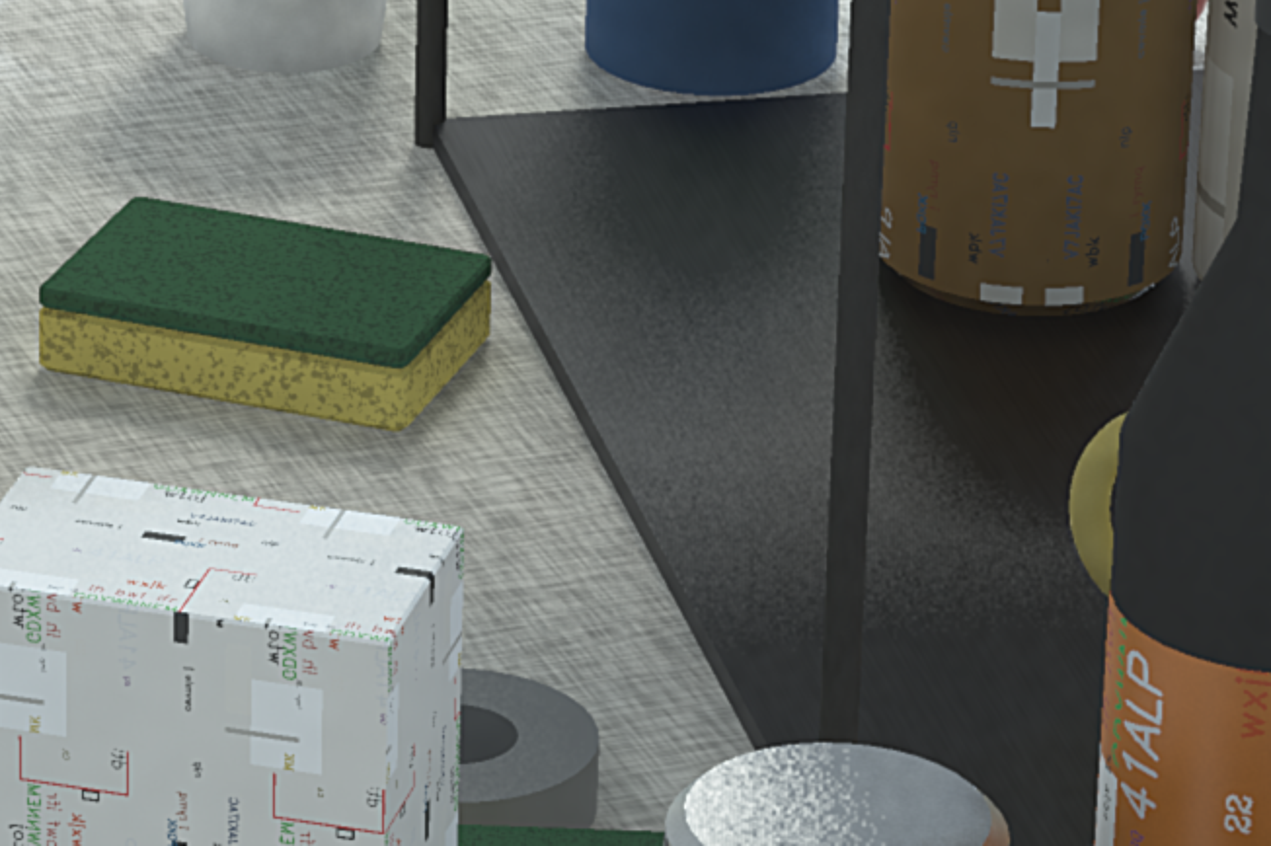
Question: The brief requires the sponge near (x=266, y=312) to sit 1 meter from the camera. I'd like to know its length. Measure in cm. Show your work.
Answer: Depth ≈ 218.0 cm
Endpoints: (51, 276), (476, 349)
Span in the image = sqrt((476 - 51)^2 + (349 - 276)^2) = 431 px
Focal length ≈ 7990 px
True span = depth * span in the image / focal length = 218.0 * 431 / 7990 = 11.8 cm
